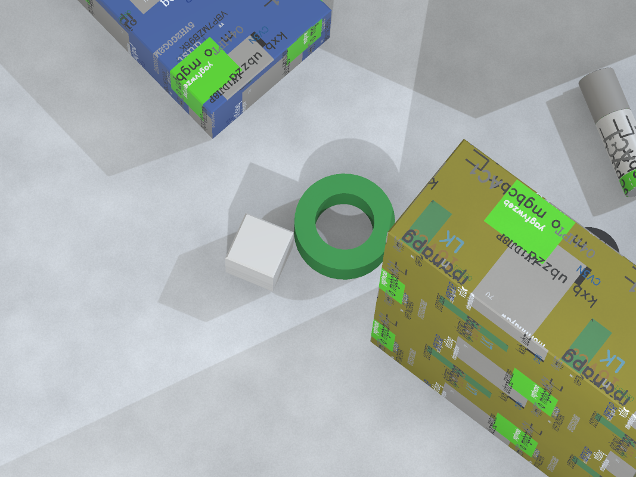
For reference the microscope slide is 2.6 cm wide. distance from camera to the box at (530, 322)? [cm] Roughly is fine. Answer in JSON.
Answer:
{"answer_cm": 118}
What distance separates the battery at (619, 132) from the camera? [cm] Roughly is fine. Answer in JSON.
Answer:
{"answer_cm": 140}
